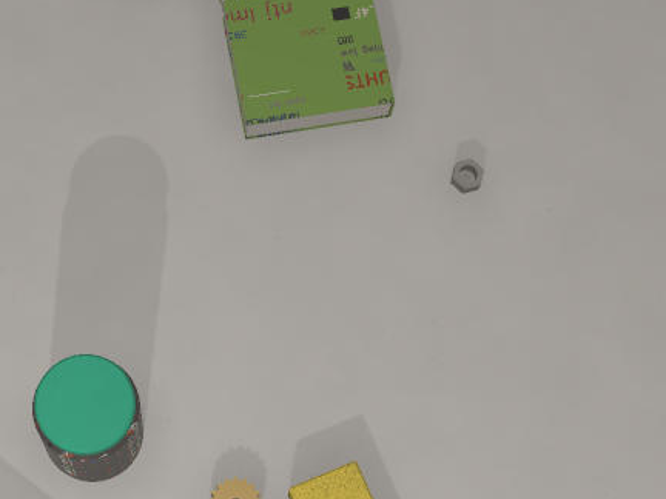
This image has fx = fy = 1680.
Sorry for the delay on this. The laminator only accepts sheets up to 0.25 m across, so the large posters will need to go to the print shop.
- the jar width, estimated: 0.08 m
